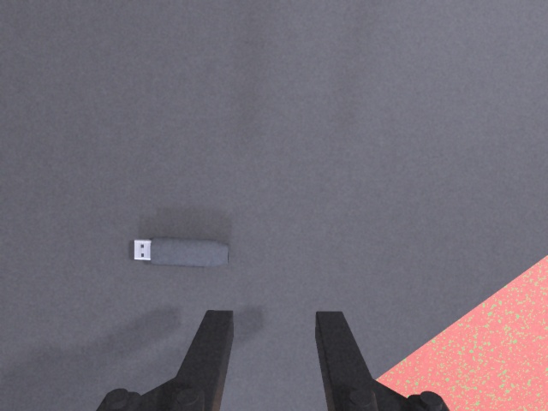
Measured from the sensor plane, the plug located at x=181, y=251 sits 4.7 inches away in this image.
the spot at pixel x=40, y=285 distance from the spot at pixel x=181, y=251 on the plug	2 inches
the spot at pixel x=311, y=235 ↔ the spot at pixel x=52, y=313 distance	3.5 inches
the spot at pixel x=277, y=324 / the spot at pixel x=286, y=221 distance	1.4 inches
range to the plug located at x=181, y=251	4.7 inches
